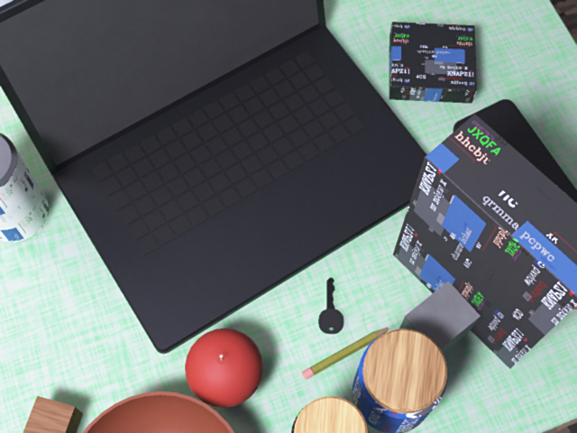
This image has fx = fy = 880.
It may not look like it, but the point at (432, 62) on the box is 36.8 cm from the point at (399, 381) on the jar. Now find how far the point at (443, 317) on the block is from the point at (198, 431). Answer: 24.3 cm
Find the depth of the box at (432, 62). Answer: 93.3 cm
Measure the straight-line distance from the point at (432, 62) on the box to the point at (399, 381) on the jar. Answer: 36.8 cm
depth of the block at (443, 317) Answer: 79.3 cm
